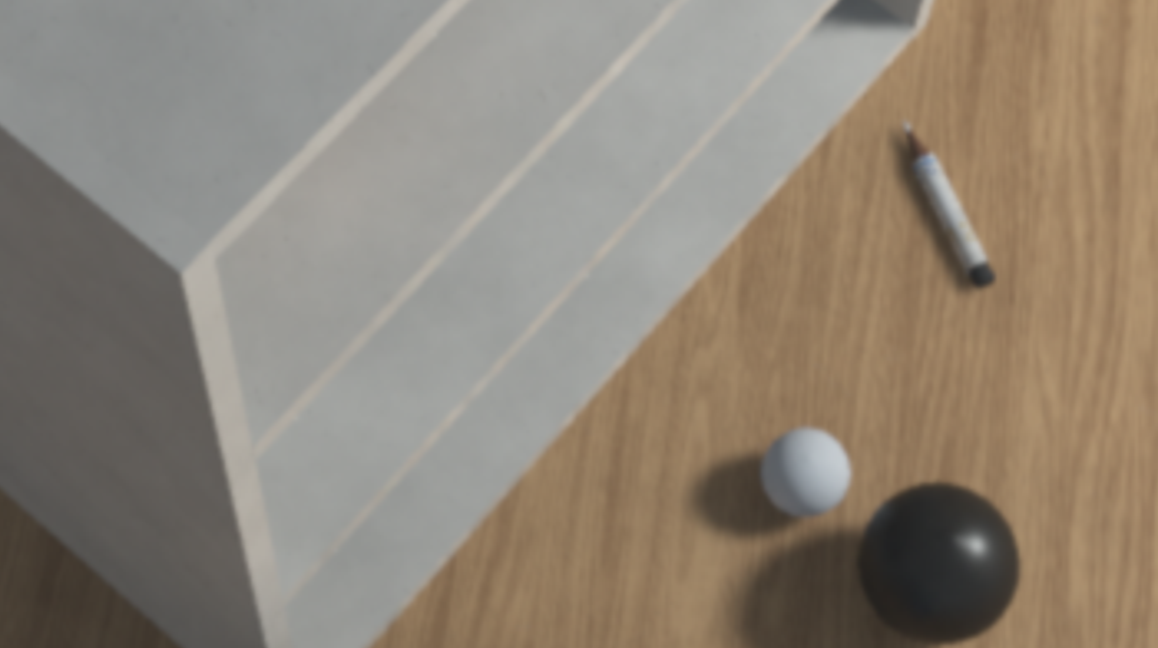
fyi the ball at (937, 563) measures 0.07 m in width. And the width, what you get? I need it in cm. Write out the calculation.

Real size: about 7.0 cm (your figure)
So the width is 7.0 cm.
